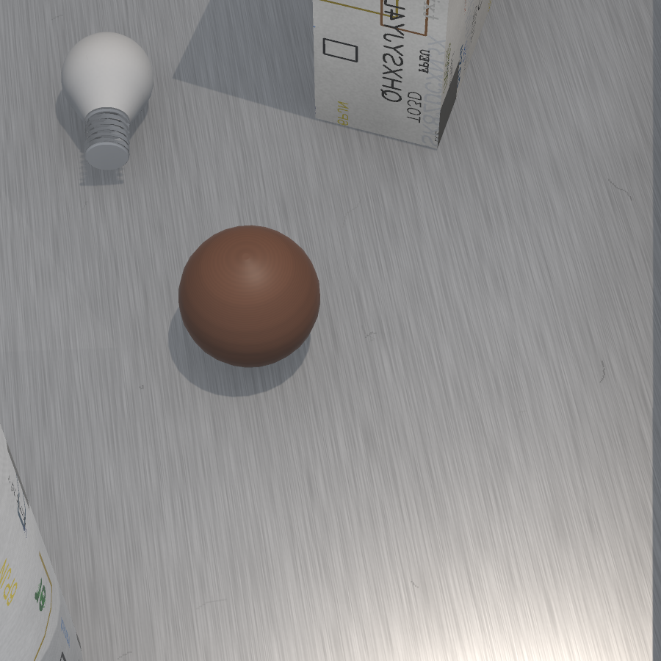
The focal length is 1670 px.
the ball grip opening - 3.4 cm
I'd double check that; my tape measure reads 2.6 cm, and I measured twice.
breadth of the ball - 2.6 cm
